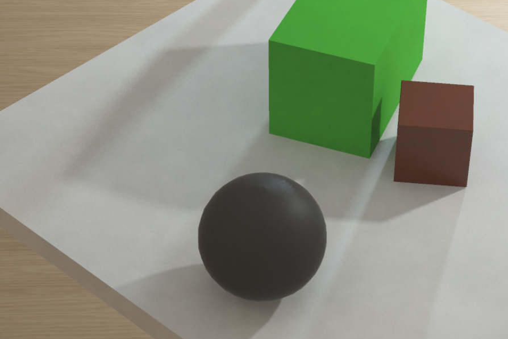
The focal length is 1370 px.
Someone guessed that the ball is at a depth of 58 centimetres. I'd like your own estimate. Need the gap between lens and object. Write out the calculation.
Physical size ≈ 5.5 cm
Opposite edges: (198, 237), (326, 237)
Apparent size = 326 − 198 = 128 px
Depth = focal length × physical size / apparent size = 1370 × 5.5 / 128 = 58.9 cm
